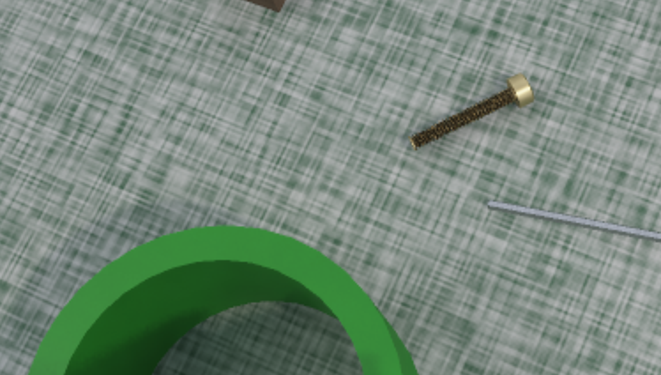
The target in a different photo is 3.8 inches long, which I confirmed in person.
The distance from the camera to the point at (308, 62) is 12.3 inches.
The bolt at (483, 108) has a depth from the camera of 11.3 inches.
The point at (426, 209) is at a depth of 11.4 inches.
